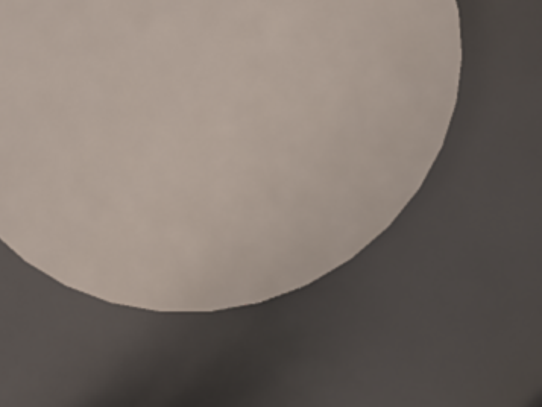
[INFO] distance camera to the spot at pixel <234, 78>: 10 centimetres
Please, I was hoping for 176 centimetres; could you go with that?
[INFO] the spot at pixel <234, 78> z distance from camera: 10 centimetres
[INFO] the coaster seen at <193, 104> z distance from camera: 10 centimetres
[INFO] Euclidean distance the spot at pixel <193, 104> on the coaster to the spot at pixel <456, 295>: 6 centimetres
